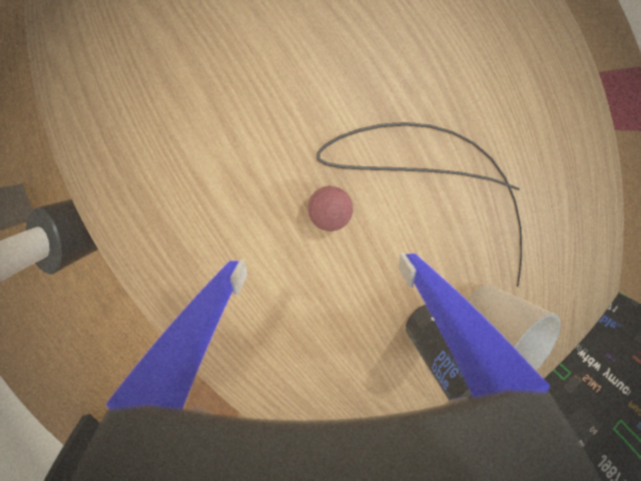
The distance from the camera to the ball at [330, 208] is 208 millimeters.
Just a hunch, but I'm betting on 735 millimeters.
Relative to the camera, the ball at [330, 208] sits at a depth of 208 millimeters.
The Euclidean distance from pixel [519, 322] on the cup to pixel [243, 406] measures 356 millimeters.
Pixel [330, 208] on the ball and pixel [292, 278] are 91 millimeters apart.
